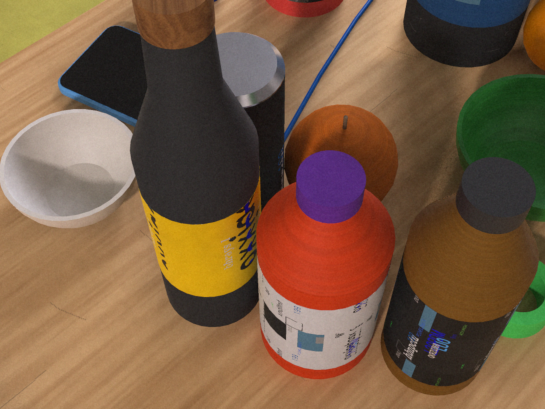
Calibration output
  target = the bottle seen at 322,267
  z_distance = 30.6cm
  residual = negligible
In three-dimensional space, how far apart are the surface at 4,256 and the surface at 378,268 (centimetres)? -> 22.5
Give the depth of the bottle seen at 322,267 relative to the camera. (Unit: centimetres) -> 30.6
